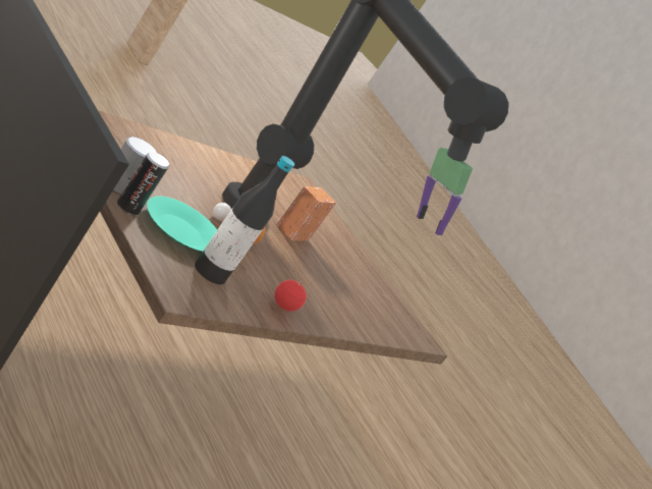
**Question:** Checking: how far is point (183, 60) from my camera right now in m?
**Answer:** Approximately 5.26 m

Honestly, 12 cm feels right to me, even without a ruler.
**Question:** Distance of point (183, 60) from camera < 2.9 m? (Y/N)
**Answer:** N

